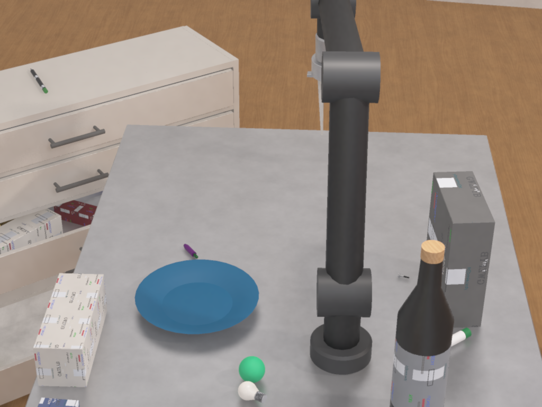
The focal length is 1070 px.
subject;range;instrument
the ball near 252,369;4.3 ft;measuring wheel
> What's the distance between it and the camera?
4.3 ft
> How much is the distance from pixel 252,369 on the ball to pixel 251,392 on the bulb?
0.1 ft
